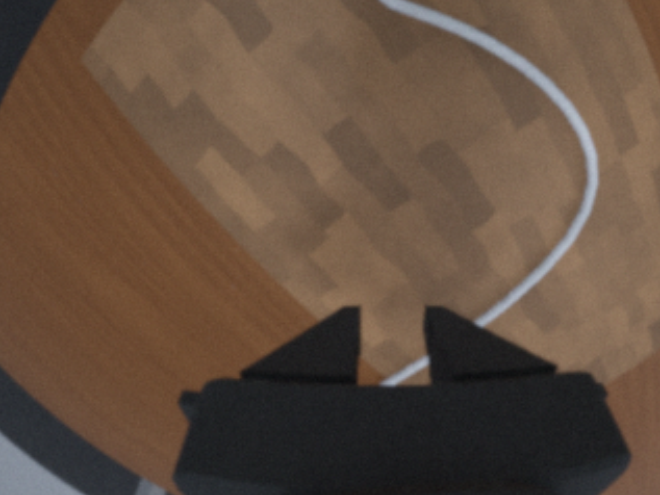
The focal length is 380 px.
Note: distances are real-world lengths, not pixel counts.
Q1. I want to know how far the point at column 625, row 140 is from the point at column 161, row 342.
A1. 38.3 centimetres.

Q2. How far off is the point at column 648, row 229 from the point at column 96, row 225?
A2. 40.6 centimetres.

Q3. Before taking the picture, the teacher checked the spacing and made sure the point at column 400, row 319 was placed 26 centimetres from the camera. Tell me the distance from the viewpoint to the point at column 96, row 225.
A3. 24.8 centimetres.

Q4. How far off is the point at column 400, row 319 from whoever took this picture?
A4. 26 centimetres.

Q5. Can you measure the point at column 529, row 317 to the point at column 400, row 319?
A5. 9.8 centimetres.

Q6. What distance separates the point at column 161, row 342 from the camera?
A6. 30.4 centimetres.

